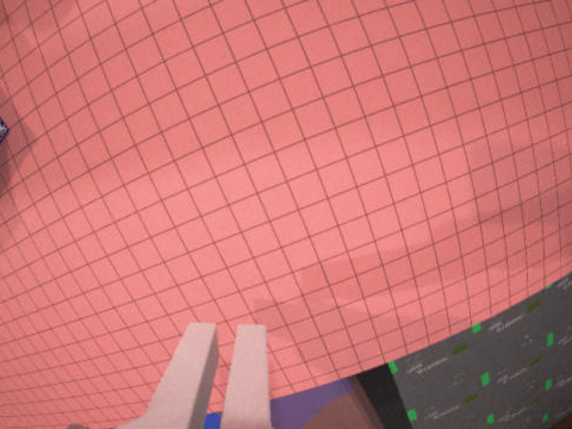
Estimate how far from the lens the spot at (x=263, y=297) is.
The spot at (x=263, y=297) sits about 12.3 centimetres away.

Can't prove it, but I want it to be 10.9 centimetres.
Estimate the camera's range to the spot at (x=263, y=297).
Close to 12.3 centimetres.

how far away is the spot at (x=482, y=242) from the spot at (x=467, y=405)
About 151.3 centimetres.

